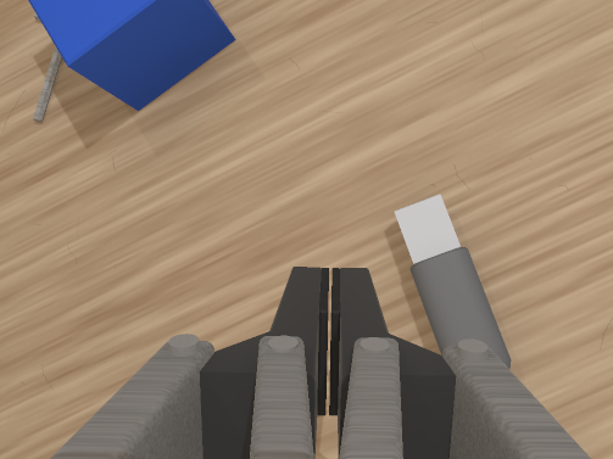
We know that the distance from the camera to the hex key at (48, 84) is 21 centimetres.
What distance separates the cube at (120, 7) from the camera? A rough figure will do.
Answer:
17 centimetres
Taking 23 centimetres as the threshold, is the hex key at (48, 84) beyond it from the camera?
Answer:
no
